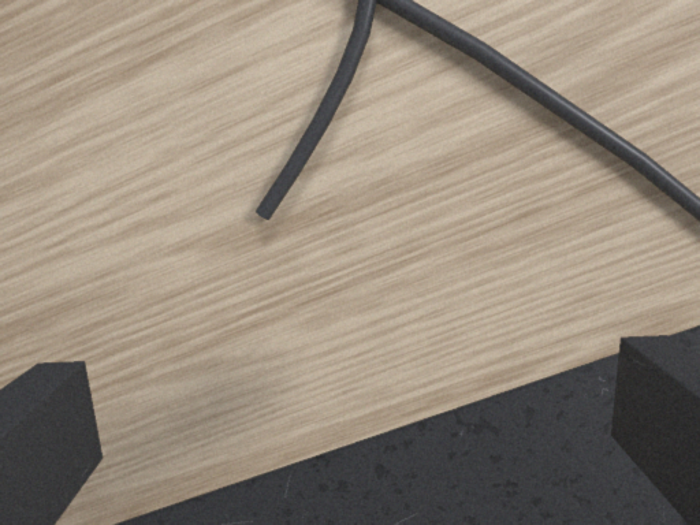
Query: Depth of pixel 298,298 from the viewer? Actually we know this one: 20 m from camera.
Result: It looks closer to 19.6 centimetres, so I'd double-check that 20 m.
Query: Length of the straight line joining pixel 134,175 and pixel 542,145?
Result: 14.2 centimetres.
